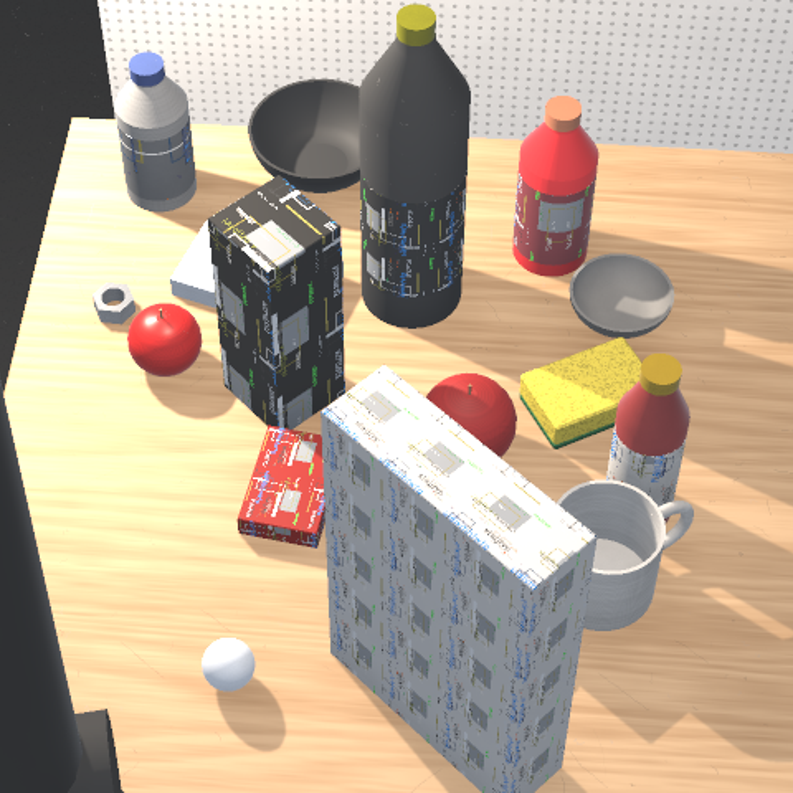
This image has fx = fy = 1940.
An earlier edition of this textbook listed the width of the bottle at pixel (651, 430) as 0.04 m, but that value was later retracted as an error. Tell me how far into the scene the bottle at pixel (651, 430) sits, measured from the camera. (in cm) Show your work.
Physical size: about 5.4 cm
Endpoints: (614, 420), (686, 435)
Size in the image = sqrt((686 - 614)^2 + (435 - 420)^2) = 74 px
Depth = focal length * physical size / size in the image = 1940 * 5.4 / 74 = 141.6 cm
